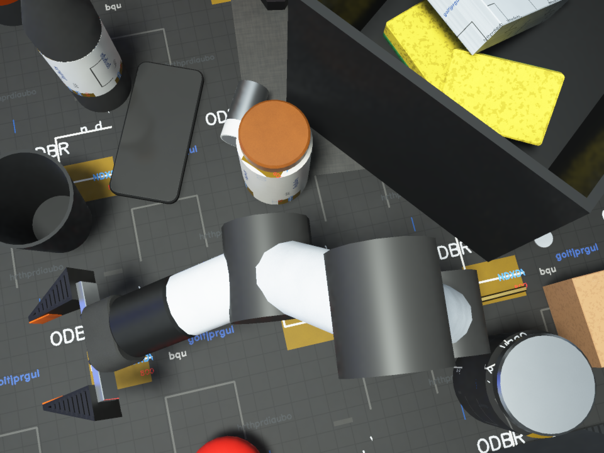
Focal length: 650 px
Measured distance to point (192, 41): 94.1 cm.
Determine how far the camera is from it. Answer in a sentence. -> Measured from the camera, point (192, 41) is 94.1 cm away.
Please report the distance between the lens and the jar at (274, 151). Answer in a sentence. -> The z-distance from the camera to the jar at (274, 151) is 73.4 cm.
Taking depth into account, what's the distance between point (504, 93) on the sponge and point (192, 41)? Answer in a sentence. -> The distance from point (504, 93) on the sponge to point (192, 41) is 44.4 cm.
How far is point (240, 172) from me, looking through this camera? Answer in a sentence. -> In camera coordinates, point (240, 172) has a depth of 90.3 cm.
